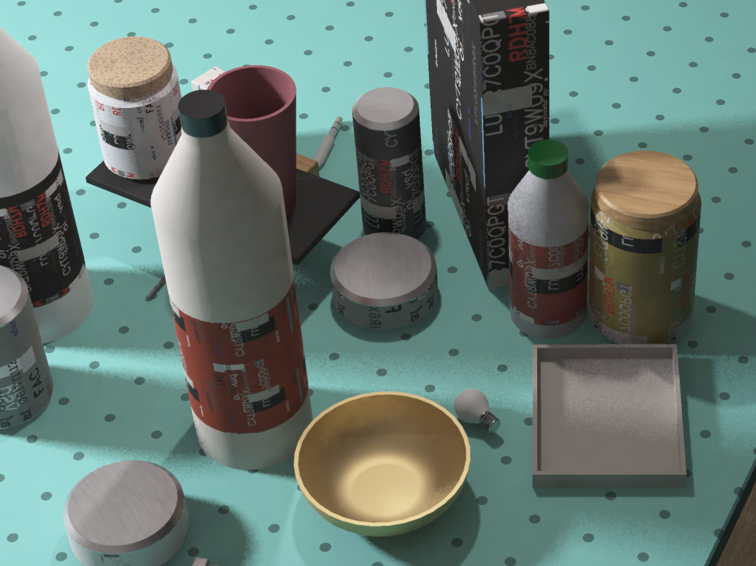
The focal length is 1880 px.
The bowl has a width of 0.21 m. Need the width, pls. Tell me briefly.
0.21 m
